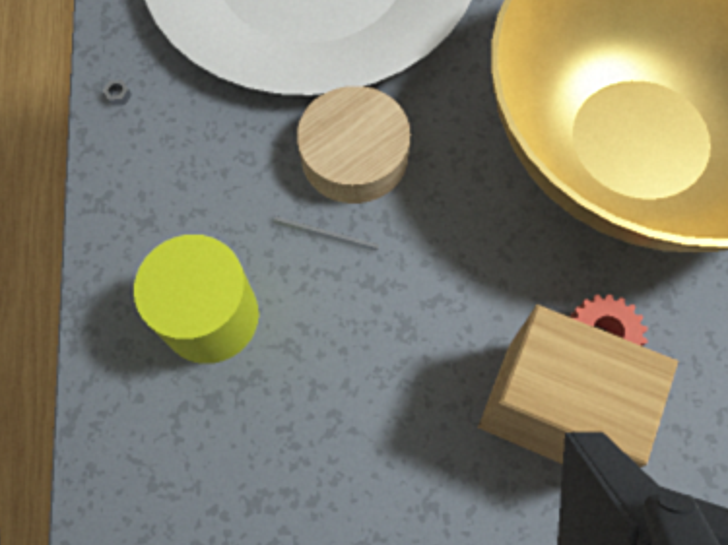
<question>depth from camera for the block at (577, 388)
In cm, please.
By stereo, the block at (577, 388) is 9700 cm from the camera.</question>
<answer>About 30.8 cm, going by the photo. Is 9700 cm a typo?</answer>
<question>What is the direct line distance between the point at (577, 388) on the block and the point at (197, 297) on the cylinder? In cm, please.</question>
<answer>That's roughly 16.9 cm.</answer>
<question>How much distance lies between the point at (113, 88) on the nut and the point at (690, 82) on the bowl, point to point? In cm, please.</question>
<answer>I get 32.6 cm.</answer>
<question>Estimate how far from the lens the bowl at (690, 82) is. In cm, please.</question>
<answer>Its depth is about 42.8 cm.</answer>
